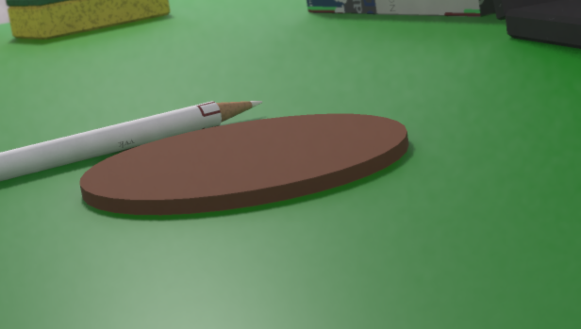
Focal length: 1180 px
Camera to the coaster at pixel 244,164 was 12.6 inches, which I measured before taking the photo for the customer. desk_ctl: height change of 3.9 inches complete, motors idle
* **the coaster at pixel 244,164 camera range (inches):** 12.6
